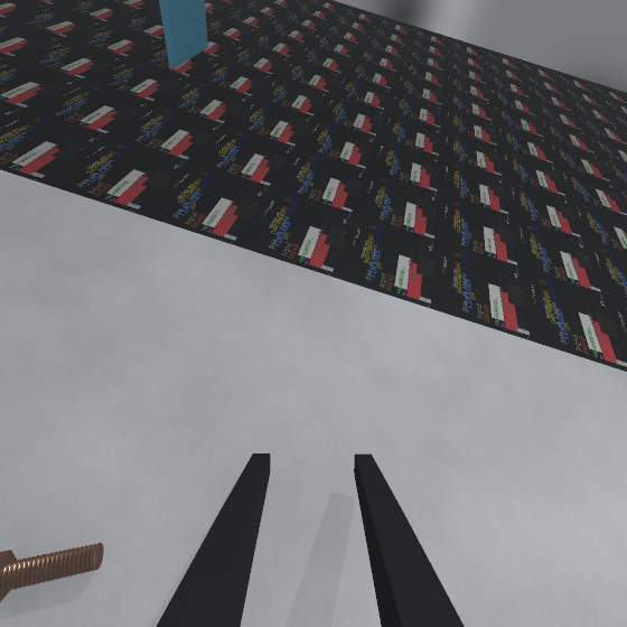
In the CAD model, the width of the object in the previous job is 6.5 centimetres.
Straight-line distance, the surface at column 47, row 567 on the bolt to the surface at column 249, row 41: 294.9 centimetres.
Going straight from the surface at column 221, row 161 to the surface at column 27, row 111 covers 83.2 centimetres.
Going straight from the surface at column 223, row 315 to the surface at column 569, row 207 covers 216.3 centimetres.
